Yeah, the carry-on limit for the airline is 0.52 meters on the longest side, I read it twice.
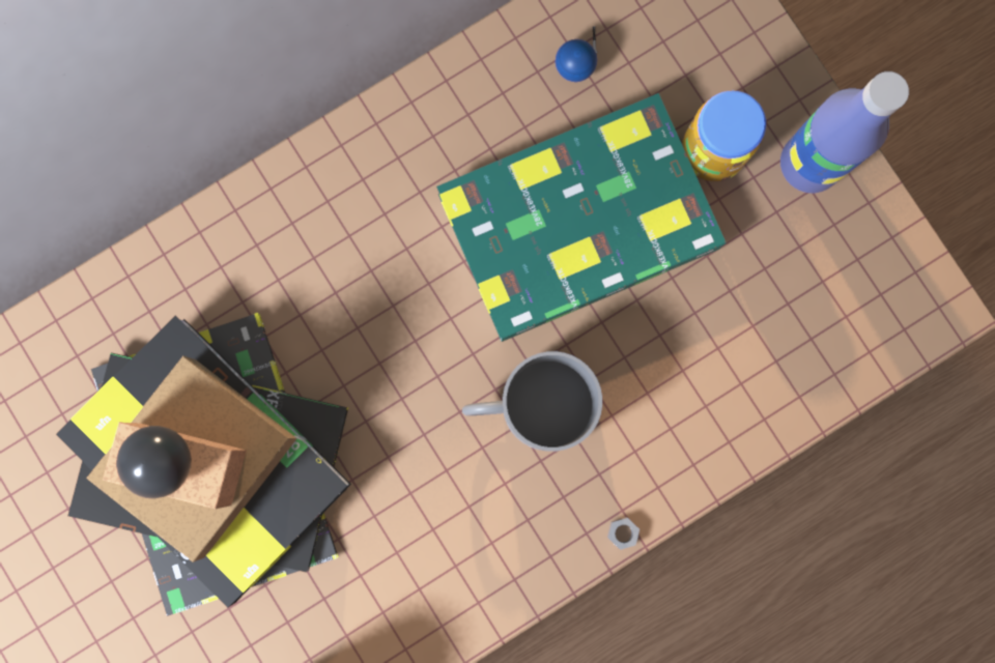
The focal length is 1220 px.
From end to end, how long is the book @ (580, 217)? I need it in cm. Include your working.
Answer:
Distance: about 111.6 cm
Opposite edges: (469, 264), (693, 168)
Size in pixels = sqrt((693 - 469)^2 + (264 - 168)^2) = 244 px
Real size = distance * size in pixels / focal length = 111.6 * 244 / 1220 = 22.3 cm
